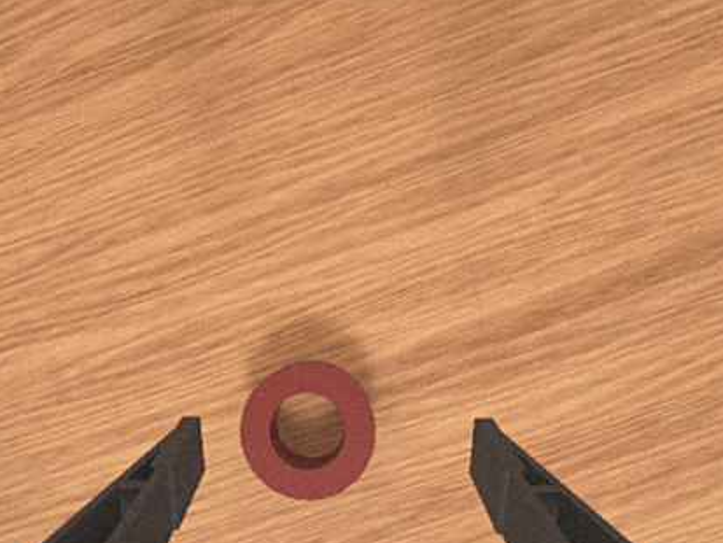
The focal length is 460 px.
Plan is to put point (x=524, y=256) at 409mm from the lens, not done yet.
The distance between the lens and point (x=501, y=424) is 206mm.
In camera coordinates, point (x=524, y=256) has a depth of 216mm.
